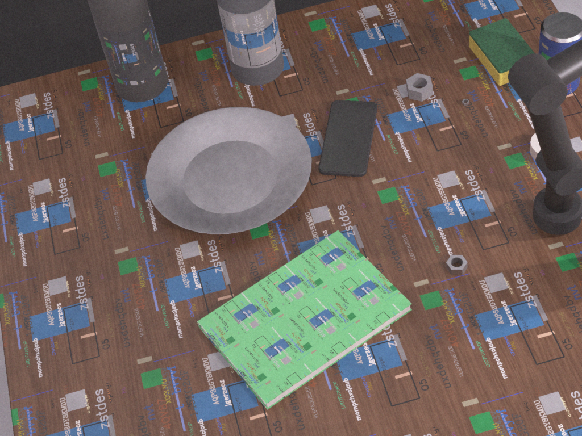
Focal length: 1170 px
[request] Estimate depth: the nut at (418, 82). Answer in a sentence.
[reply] The camera sees the nut at (418, 82) at a depth of 1.86 m.
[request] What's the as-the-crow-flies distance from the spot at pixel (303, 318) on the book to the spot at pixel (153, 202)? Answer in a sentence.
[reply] The direct distance between the spot at pixel (303, 318) on the book and the spot at pixel (153, 202) works out to 0.31 m.
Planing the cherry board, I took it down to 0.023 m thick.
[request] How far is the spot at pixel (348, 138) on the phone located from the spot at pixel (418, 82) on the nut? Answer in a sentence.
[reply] Measured point to point, the spot at pixel (348, 138) on the phone and the spot at pixel (418, 82) on the nut are 0.16 m apart.
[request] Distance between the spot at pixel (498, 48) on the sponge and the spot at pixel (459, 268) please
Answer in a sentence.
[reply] The segment joining the spot at pixel (498, 48) on the sponge and the spot at pixel (459, 268) has a length of 0.42 m.
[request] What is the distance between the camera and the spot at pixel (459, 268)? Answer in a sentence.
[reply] The camera is separated from the spot at pixel (459, 268) by 1.62 m.
